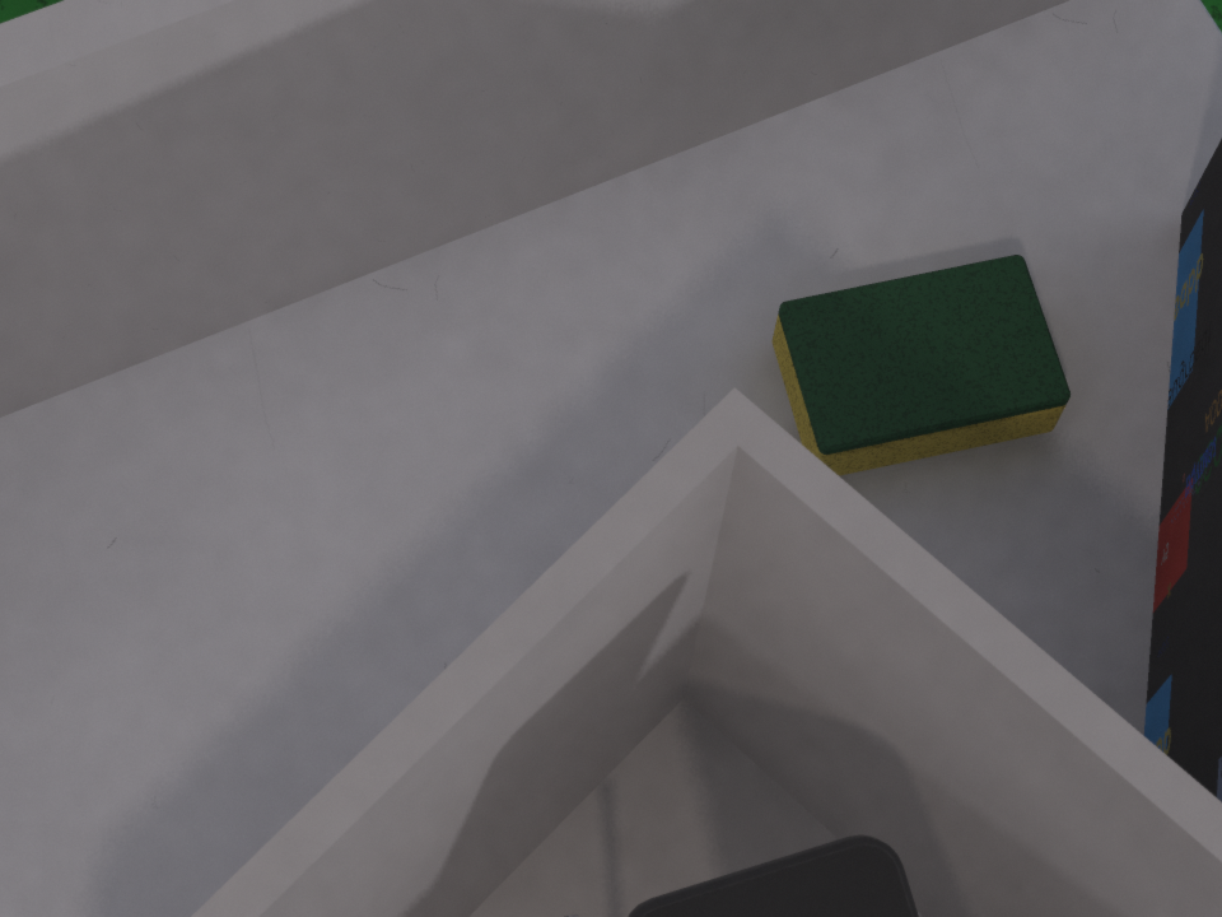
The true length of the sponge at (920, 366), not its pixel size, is 93 millimeters.
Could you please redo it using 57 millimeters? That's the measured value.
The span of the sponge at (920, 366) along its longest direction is 57 millimeters.
